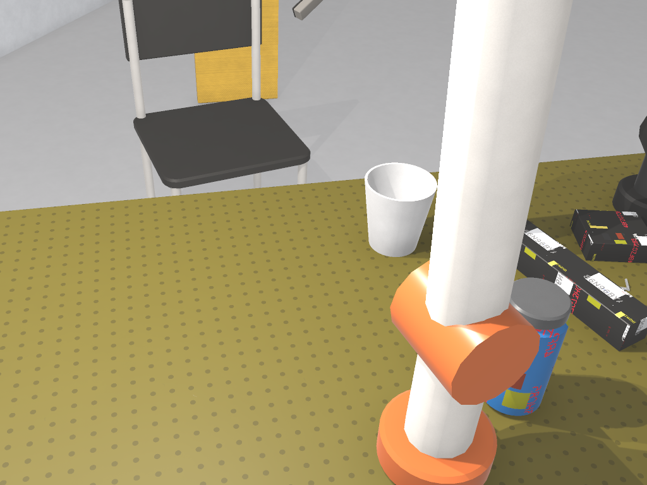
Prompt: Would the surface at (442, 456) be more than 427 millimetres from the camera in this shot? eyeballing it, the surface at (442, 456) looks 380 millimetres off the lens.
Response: yes

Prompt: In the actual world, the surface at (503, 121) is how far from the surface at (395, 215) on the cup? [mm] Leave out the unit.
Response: 426

